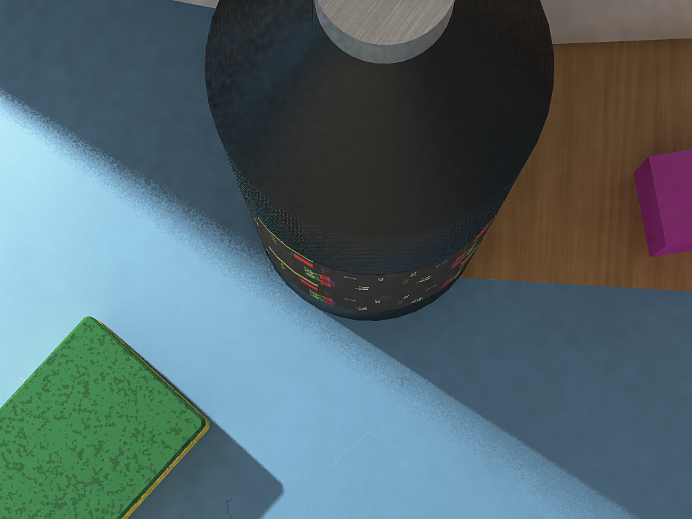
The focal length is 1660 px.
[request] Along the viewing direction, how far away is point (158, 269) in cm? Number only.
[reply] 64.6
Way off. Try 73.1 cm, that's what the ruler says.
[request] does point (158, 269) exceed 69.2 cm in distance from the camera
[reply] yes
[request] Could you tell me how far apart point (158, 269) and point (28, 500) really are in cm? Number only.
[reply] 11.5
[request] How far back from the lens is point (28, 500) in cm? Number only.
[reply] 68.9
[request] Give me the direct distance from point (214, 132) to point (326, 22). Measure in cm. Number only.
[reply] 35.2
